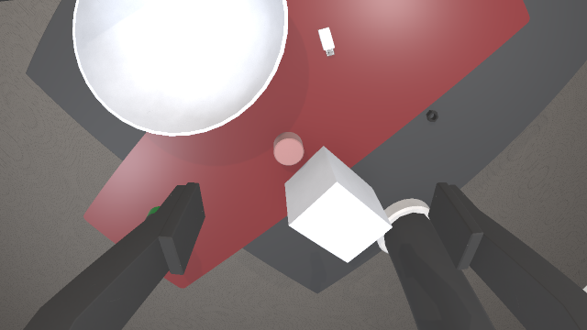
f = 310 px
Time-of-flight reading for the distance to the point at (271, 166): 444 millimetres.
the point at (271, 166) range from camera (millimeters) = 444
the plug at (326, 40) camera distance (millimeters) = 358
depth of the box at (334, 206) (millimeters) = 362
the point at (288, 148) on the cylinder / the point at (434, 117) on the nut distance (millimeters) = 224
